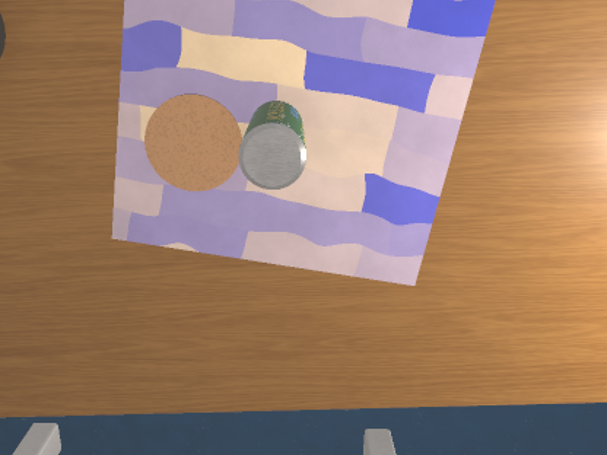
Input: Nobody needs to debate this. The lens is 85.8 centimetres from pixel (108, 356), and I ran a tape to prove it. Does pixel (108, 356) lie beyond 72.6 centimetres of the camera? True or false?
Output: true
